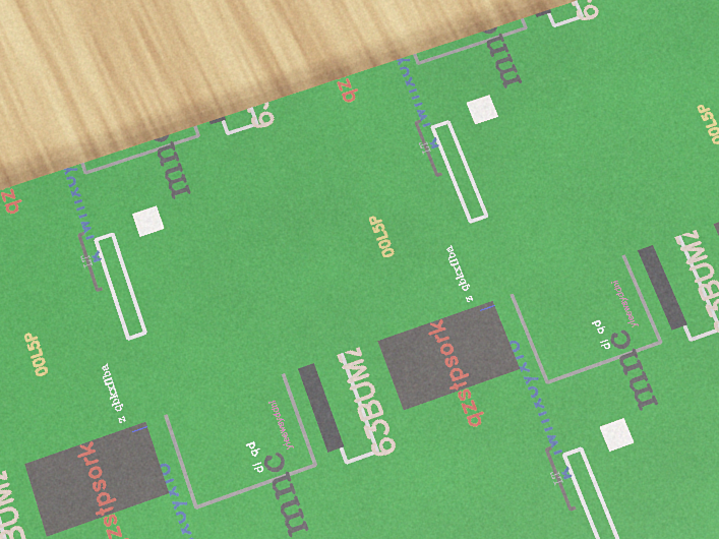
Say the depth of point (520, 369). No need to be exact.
15 in

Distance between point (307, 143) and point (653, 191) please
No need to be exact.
4 in

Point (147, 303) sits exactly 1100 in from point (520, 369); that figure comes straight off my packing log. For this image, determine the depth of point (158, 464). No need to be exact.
15 in

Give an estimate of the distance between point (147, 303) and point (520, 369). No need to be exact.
Roughly 4 in. The 1100 in figure must have the wrong number or unit.

